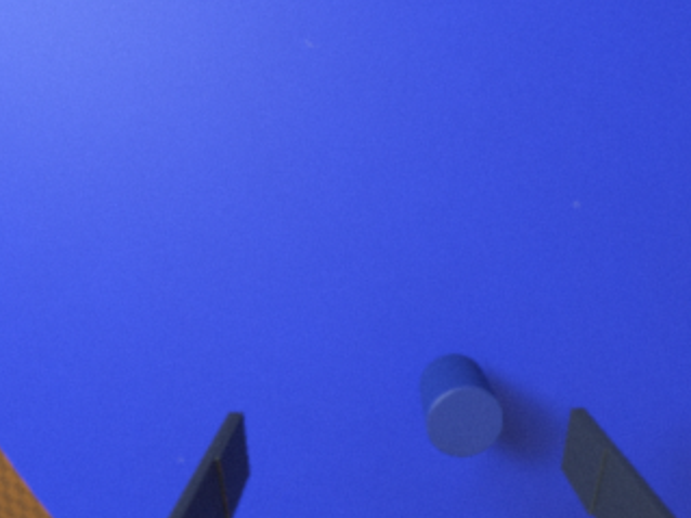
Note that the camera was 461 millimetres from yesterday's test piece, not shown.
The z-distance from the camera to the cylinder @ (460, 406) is 183 millimetres.
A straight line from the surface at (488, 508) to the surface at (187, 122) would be 244 millimetres long.
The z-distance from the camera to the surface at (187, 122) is 221 millimetres.
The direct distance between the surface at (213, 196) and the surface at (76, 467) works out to 184 millimetres.
